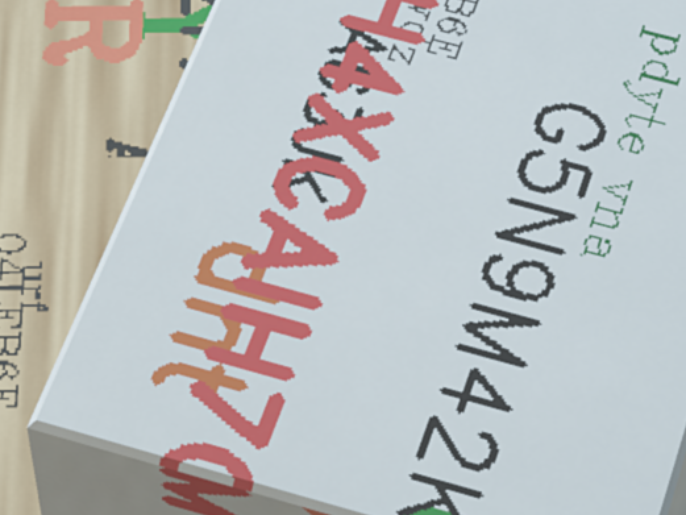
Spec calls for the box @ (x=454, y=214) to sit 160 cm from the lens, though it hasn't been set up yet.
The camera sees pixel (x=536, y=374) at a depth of 33.3 cm.
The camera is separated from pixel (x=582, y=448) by 32.8 cm.
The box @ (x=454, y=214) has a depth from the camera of 34.5 cm.
